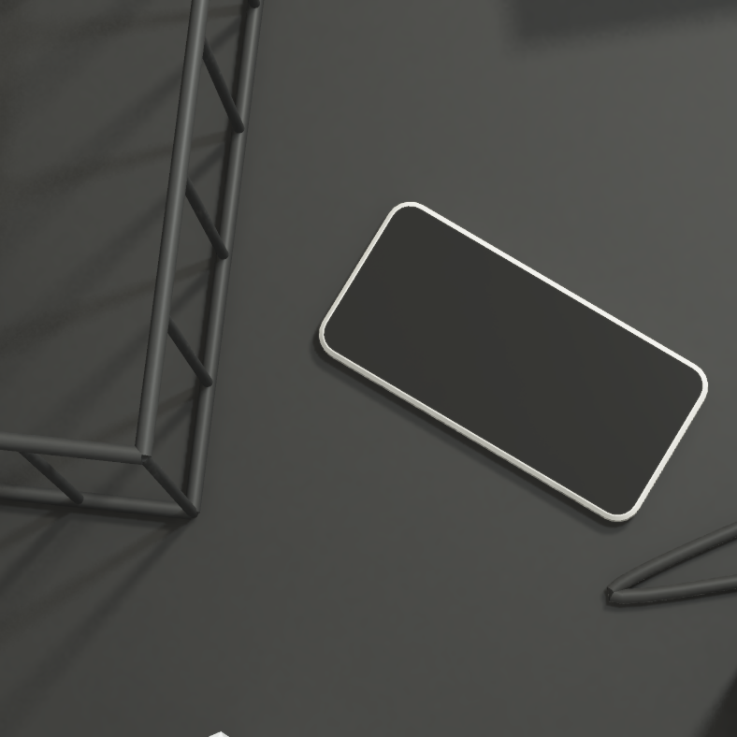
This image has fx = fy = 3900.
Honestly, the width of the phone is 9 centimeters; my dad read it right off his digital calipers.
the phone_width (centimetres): 9
